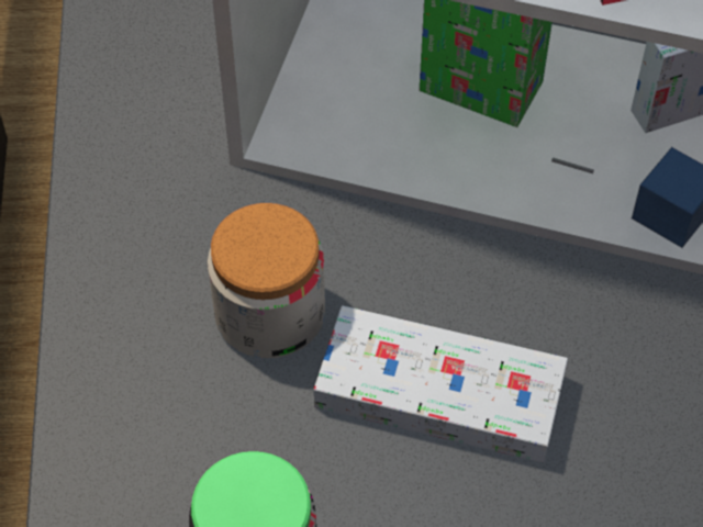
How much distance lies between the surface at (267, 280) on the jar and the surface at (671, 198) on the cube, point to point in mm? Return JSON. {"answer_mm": 329}
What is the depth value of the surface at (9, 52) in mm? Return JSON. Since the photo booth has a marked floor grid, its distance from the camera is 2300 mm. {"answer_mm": 2300}
